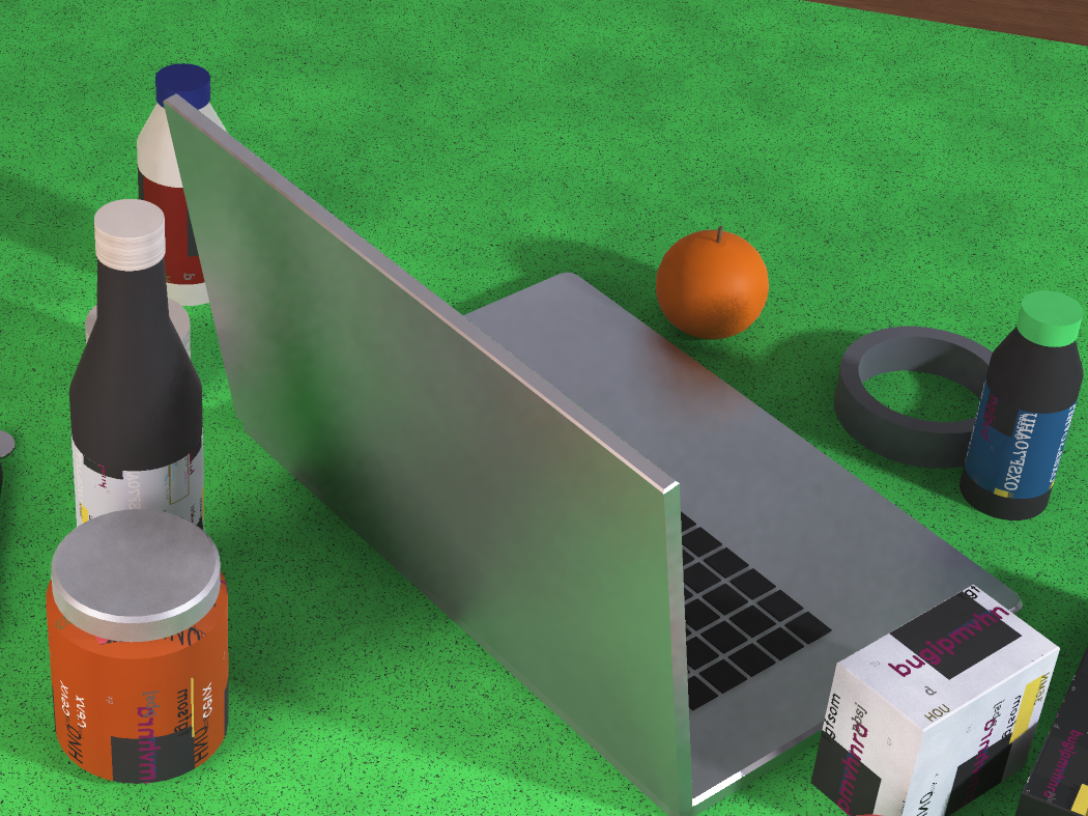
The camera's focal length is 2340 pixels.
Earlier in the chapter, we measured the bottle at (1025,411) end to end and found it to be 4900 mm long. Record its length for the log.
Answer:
Roughly 126 mm. The 4900 mm figure must have the wrong number or unit.
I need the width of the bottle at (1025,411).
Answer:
Something like 46 mm.
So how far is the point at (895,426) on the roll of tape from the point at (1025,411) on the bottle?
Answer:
It's about 83 mm.
